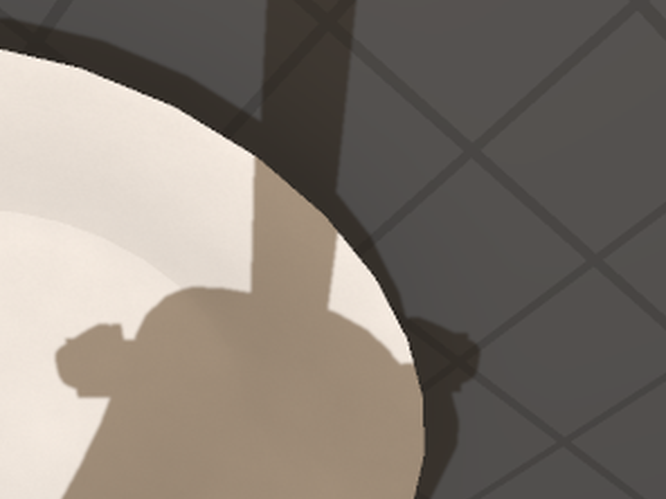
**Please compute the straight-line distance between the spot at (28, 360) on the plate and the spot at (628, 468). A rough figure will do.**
approximately 16 centimetres

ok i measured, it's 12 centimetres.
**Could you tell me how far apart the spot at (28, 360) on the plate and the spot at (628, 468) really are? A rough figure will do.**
12 centimetres

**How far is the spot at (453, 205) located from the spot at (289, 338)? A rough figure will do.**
approximately 4 centimetres

